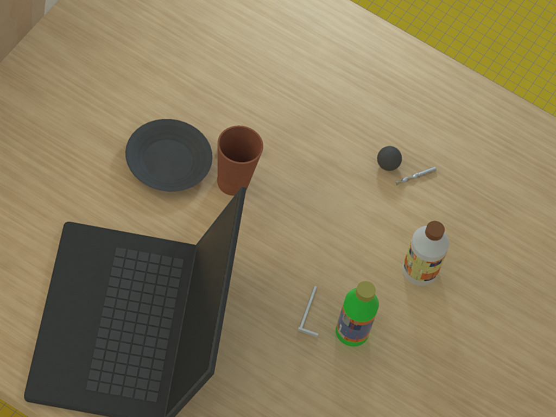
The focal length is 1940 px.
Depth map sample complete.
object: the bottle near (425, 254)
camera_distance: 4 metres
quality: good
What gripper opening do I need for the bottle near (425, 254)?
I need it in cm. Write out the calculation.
Depth: about 400.0 cm (from the question)
Opposite edges: (409, 246), (443, 259)
Apparent size = sqrt((443 - 409)^2 + (259 - 246)^2) = 36 px
Physical size = depth * apparent size / focal length = 400.0 * 36 / 1940 = 7.4 cm
